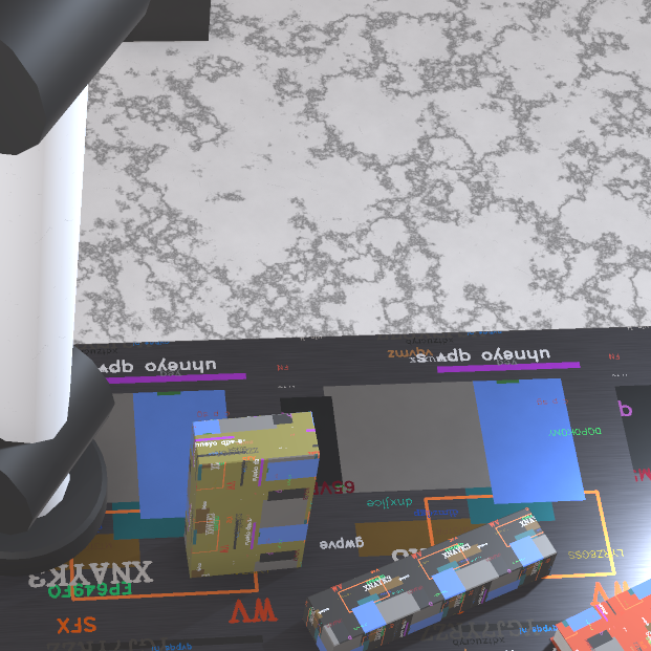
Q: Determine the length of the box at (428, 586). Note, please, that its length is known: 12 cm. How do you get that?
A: Actual size = 12.0 cm (given)
So the length is 12.0 cm.
